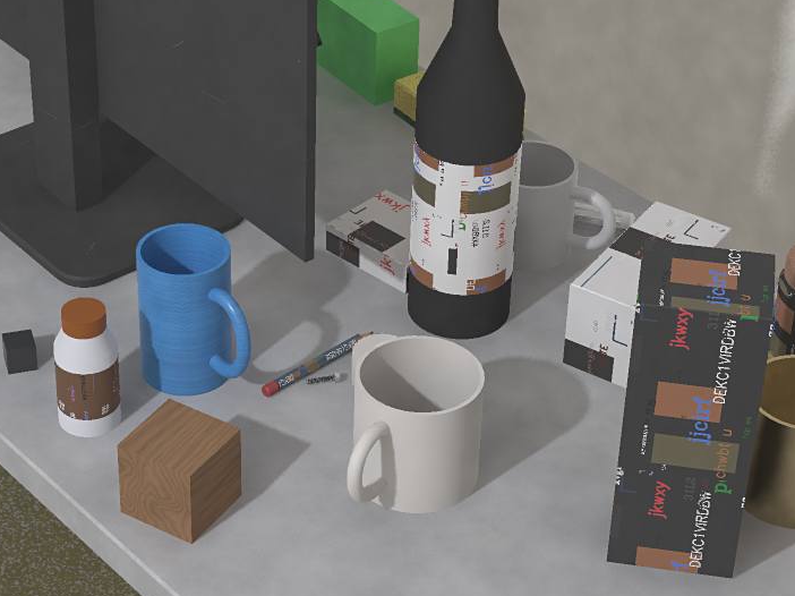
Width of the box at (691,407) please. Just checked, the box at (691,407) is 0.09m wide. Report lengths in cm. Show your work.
Actual size = 9.0 cm, as given
So the width is 9.0 cm.
